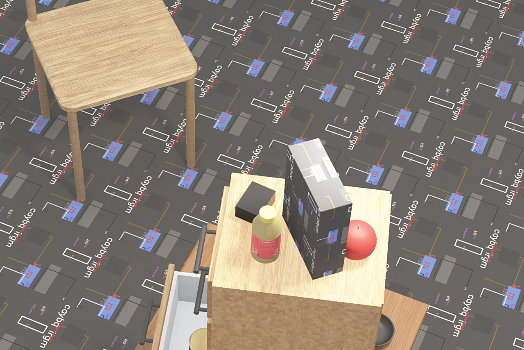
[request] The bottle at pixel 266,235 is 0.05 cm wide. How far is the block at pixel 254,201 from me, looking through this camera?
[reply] 2.45 m.
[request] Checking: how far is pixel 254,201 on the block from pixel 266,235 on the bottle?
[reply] 0.13 m.
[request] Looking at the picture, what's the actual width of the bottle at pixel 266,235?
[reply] Roughly 0.05 m. The 0.05 cm figure must have the wrong number or unit.
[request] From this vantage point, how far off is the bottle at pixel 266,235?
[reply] 2.33 m.
